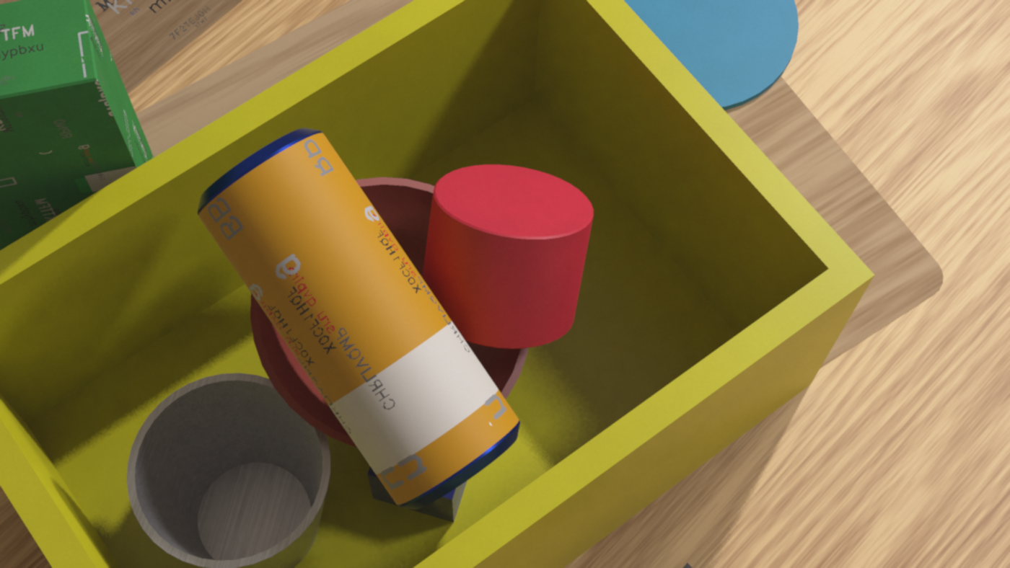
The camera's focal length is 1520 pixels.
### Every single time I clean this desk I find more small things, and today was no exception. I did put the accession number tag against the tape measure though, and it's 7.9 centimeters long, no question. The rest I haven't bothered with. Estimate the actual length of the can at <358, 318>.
13.3 centimeters

